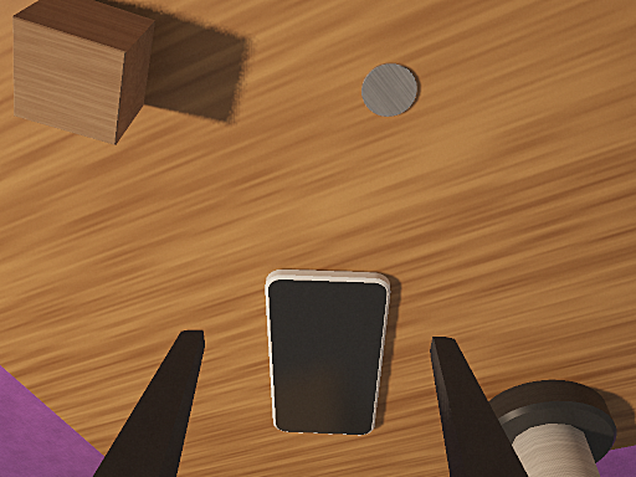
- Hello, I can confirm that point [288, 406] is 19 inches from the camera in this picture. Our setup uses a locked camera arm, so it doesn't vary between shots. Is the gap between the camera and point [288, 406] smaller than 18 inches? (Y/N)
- N
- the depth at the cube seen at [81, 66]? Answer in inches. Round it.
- ~10 inches
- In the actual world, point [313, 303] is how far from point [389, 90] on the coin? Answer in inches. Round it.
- ~7 inches
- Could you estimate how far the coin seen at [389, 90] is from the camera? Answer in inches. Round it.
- ~13 inches
